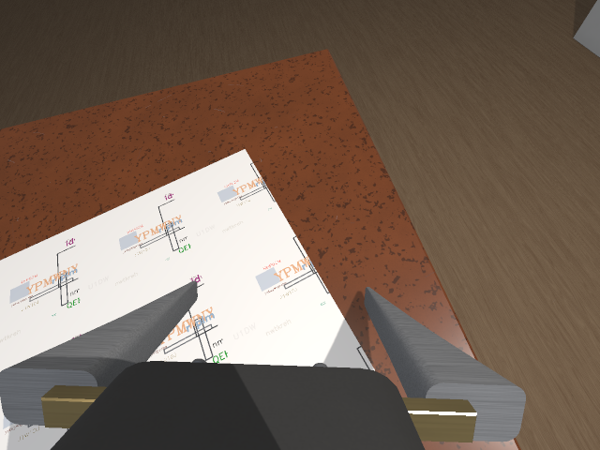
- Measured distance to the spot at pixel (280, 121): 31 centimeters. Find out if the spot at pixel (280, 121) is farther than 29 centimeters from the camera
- yes
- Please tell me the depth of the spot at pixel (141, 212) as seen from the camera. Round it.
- The camera is 27 centimeters from the spot at pixel (141, 212).
